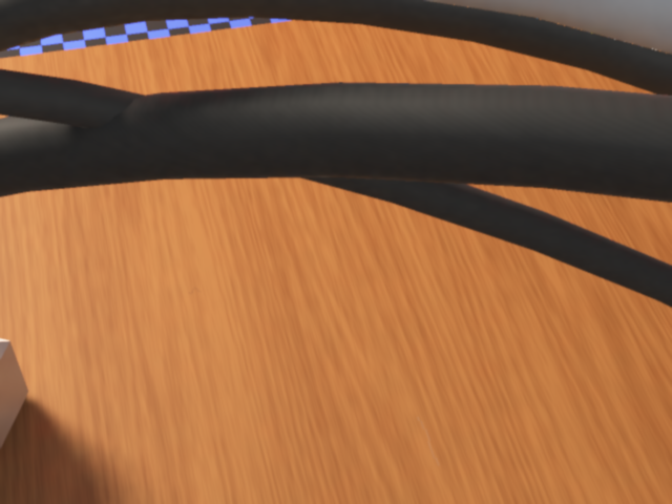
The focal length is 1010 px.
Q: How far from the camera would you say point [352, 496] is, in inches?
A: I'd estimate 13.3 inches.
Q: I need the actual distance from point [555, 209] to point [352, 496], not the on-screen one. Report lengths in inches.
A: I get 6.2 inches.
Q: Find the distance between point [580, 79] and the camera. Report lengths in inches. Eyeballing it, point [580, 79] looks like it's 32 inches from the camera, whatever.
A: Estimated at 18.8 inches.
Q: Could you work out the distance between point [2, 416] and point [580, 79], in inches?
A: Around 11.8 inches.
